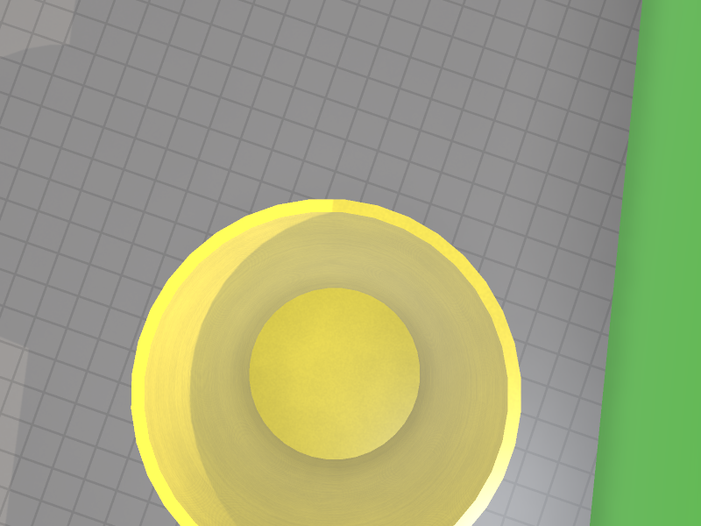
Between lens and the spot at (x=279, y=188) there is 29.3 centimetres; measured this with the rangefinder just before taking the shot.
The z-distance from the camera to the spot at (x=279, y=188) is 29.3 centimetres.
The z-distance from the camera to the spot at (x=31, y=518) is 28.8 centimetres.
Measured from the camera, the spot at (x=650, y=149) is 26.9 centimetres away.
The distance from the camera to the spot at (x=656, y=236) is 25.4 centimetres.
